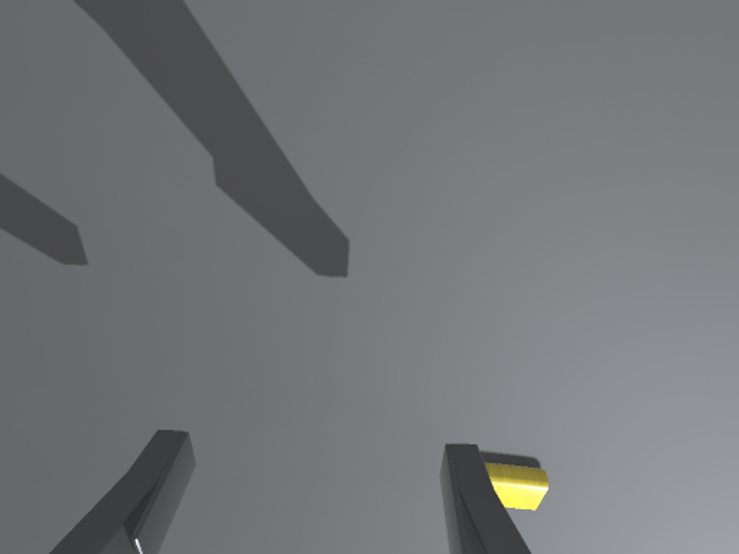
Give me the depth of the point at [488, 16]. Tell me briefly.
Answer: The point at [488, 16] is at a depth of 0.12m.
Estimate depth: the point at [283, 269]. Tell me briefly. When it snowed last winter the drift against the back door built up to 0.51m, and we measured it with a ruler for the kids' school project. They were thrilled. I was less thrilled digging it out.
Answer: The point at [283, 269] sits 0.165m from the camera.
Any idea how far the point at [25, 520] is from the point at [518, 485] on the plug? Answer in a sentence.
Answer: The direct distance between the point at [518, 485] on the plug and the point at [25, 520] works out to 0.29m.
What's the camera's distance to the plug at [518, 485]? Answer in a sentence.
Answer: Seen from the camera, the plug at [518, 485] lies at a depth of 0.214m.
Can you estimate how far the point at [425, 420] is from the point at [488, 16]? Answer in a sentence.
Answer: In the real scene, the point at [488, 16] and the point at [425, 420] are separated by 0.166m, point to point.
